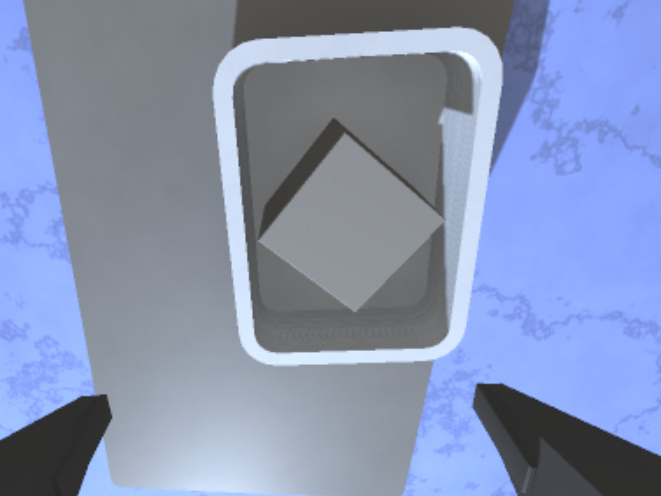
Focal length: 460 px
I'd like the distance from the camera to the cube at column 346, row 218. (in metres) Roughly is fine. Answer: 0.18
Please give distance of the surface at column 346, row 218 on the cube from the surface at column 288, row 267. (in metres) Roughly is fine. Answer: 0.07
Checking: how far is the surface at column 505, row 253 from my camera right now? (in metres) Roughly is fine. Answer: 0.26
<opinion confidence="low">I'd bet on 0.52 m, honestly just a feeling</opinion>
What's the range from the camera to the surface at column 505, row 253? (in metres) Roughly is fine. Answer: 0.26
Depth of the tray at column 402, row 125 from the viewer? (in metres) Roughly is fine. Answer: 0.22
